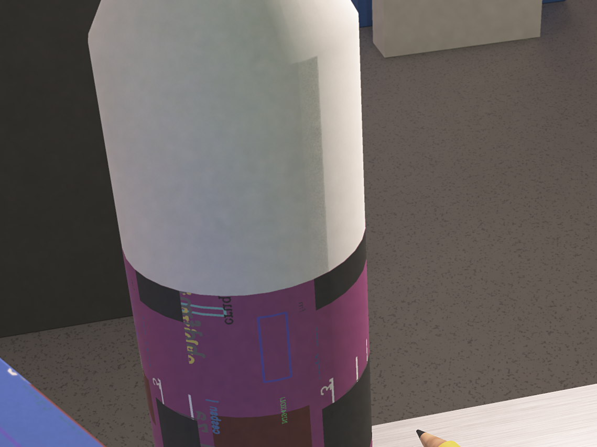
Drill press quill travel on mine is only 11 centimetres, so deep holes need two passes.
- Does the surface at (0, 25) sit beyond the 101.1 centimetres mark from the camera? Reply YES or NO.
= YES.
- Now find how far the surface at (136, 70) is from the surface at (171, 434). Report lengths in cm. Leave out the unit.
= 14.7
